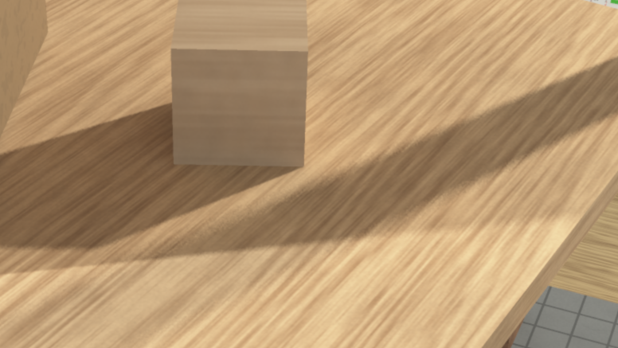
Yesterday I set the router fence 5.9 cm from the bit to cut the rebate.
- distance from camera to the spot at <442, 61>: 34.8 cm
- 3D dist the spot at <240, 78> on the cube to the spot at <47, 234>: 5.3 cm
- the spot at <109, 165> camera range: 30.1 cm
